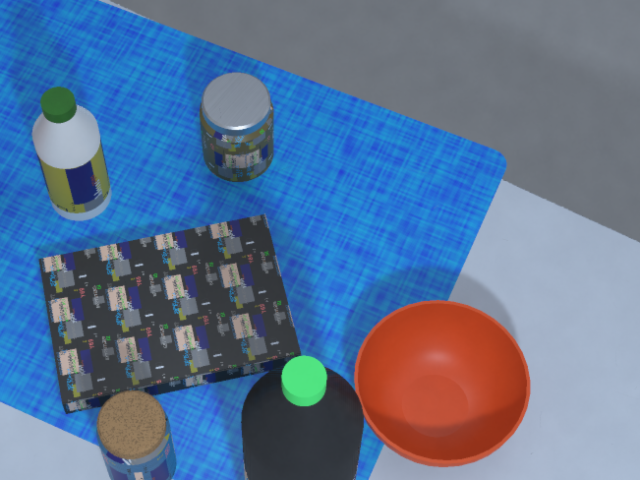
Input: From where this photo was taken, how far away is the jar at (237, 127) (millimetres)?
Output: Approximately 1258 millimeters.
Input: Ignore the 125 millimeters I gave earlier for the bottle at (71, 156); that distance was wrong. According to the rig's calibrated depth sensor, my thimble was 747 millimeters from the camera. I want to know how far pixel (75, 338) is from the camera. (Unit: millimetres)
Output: 1232 millimeters from the camera.
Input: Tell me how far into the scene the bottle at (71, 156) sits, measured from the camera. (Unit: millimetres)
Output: The depth is 1219 millimeters.
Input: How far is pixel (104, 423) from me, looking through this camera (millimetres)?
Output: I'd say 1105 millimeters.
